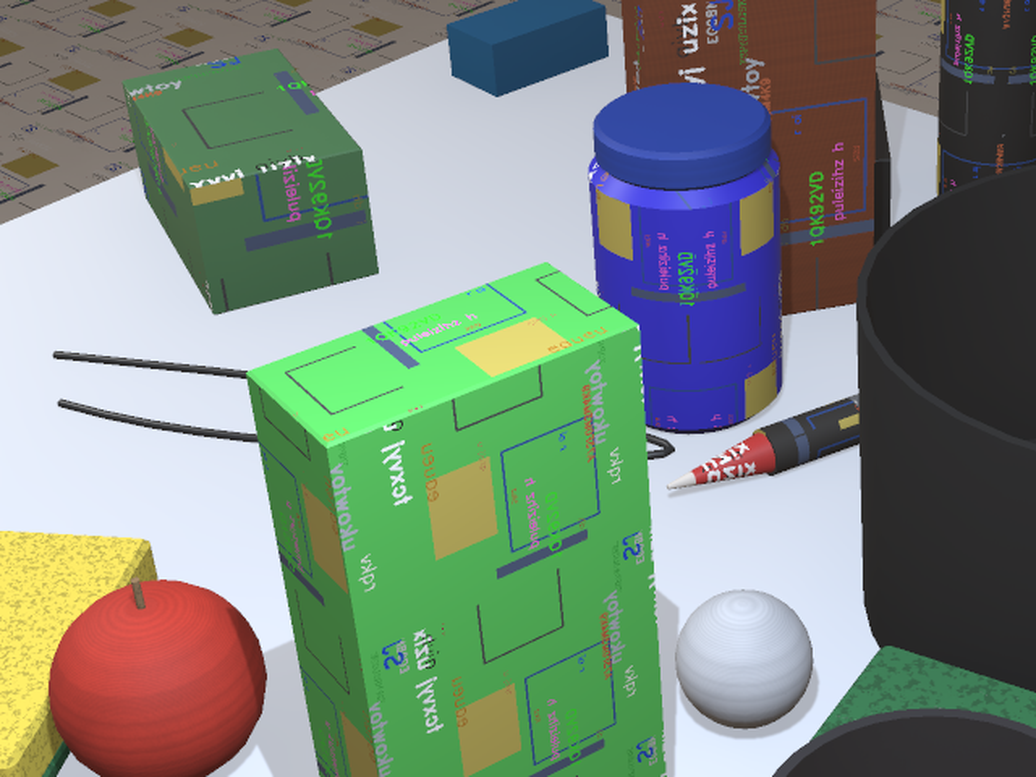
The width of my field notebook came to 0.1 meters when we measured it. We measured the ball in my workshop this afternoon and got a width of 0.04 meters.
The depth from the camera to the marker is 0.71 meters.
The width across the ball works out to 0.04 meters.
